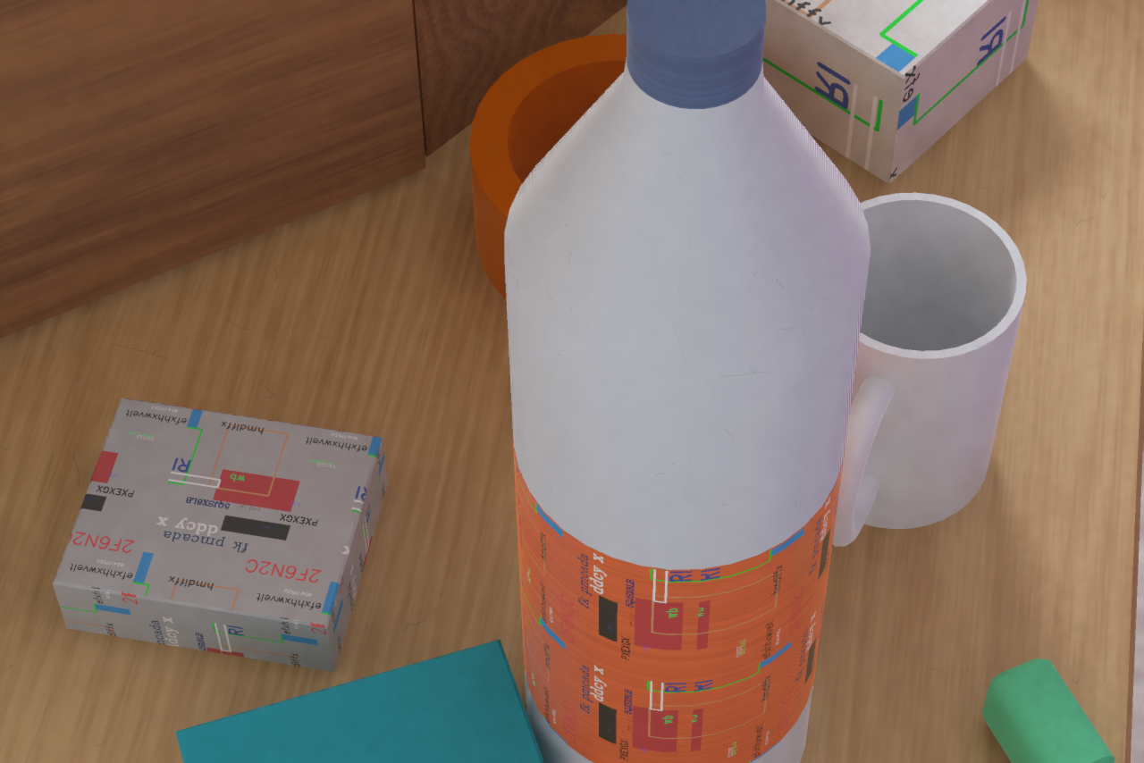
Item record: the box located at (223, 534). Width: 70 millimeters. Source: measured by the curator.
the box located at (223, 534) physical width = 70 millimeters.
